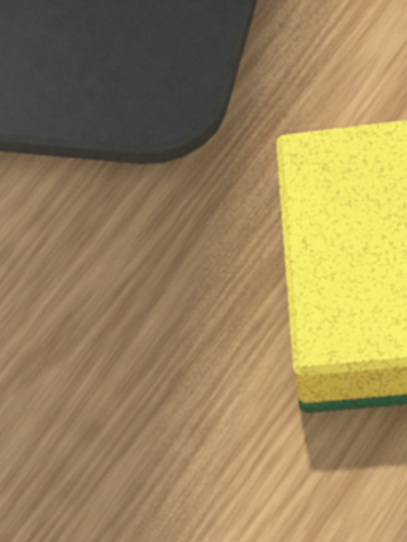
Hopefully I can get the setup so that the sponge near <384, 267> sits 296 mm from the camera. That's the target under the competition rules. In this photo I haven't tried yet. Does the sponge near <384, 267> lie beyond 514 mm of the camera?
no

